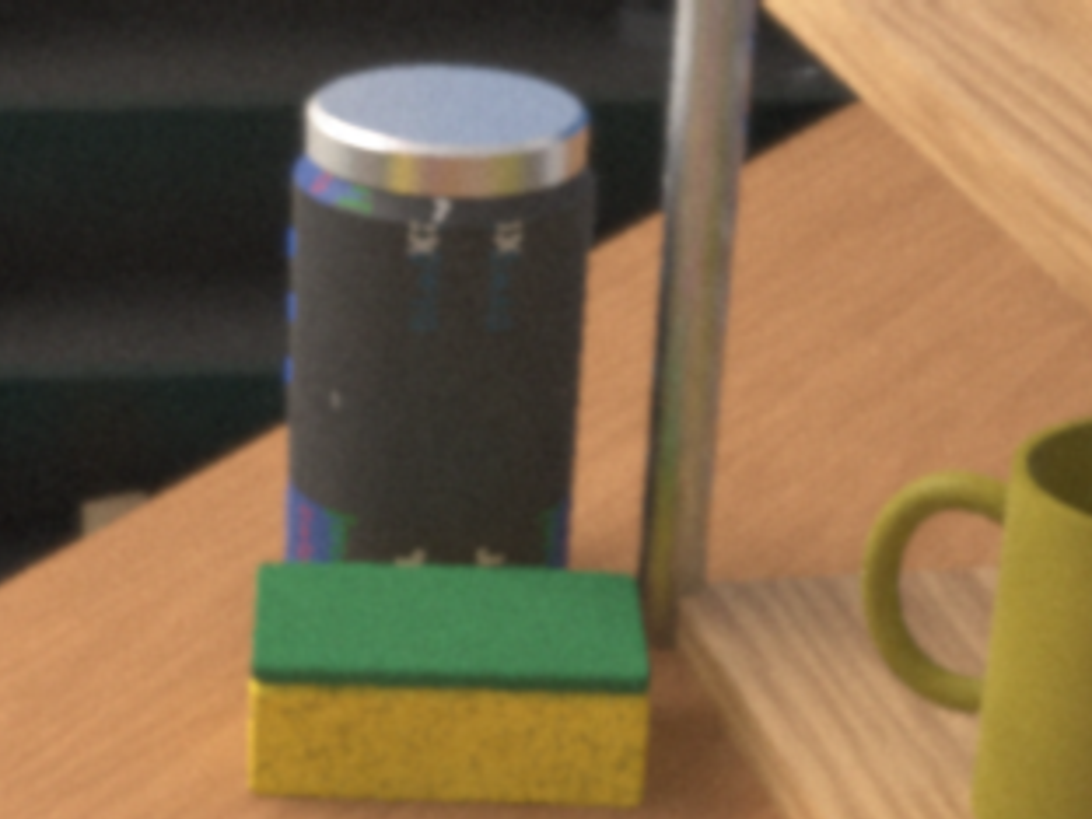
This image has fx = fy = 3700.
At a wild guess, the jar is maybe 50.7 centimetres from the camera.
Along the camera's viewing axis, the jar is 99.1 centimetres out.
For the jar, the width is 7.9 centimetres.
